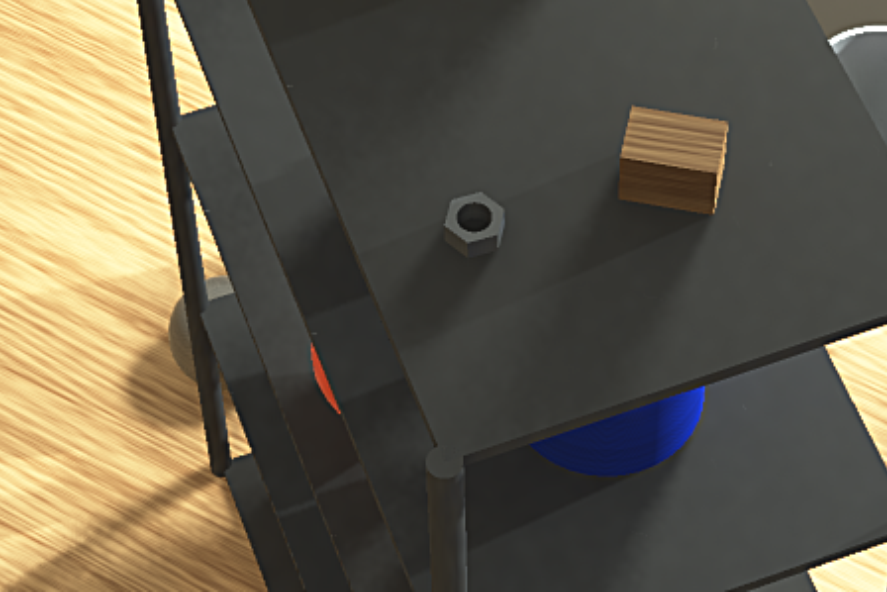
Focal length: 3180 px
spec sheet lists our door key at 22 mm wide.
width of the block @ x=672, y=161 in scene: 29 mm
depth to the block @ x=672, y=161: 934 mm
